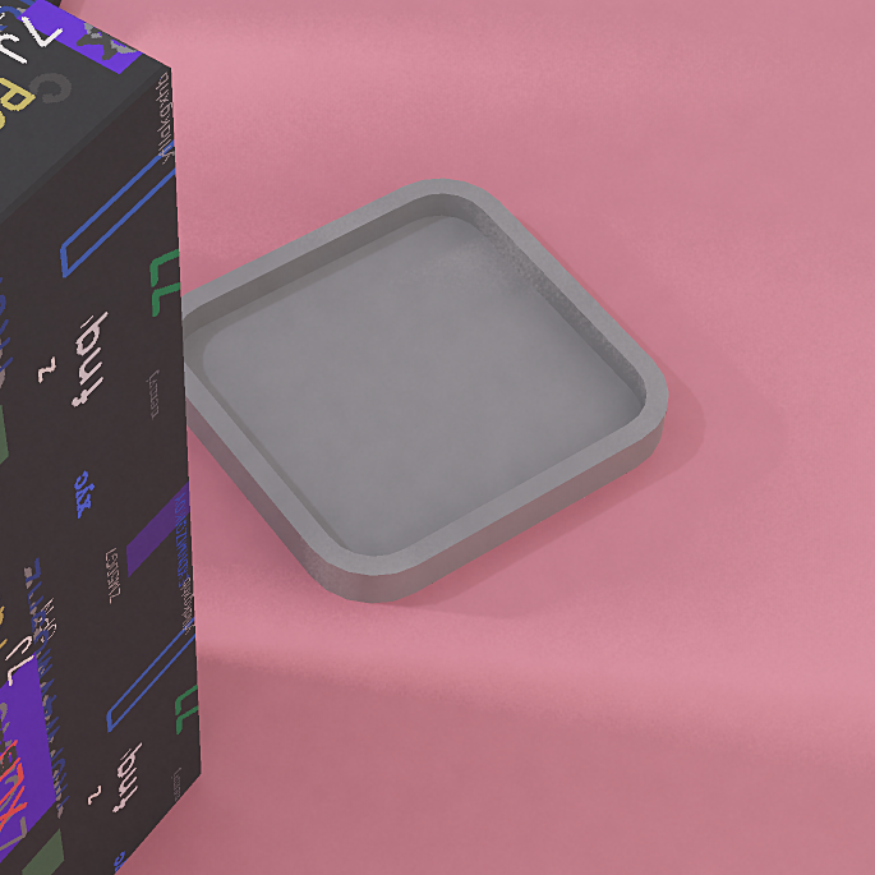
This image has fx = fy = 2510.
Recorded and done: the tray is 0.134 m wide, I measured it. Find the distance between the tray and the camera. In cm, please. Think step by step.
Physical span = 13.4 cm, as given
Edge pixels: (233, 481), (579, 285)
Span in pixels = √((579 − 233)² + (481 − 285)²) = 398 px
Distance from the camera = focal length × physical span ÷ span in pixels = 2510 × 13.4 ÷ 398 = 84.5 cm
